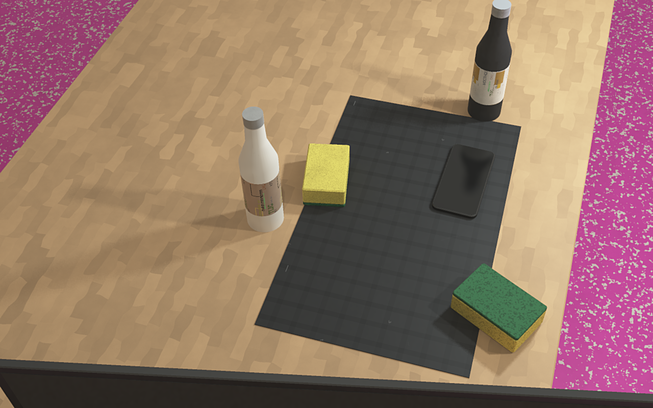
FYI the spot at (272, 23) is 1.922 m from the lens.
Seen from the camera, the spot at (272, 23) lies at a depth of 1.922 m.
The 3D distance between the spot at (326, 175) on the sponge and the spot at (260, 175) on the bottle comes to 0.182 m.
